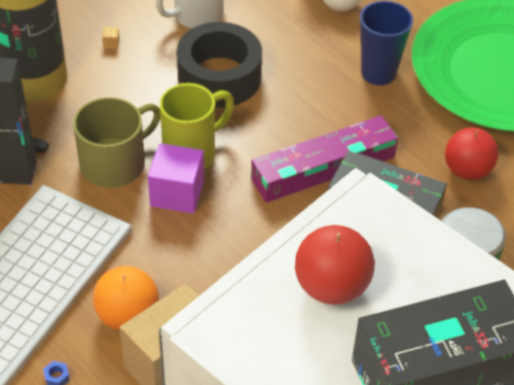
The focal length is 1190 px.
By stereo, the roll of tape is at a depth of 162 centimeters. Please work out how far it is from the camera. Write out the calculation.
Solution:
Depth = 162.0 cm, as given
So the depth is 162.0 cm.
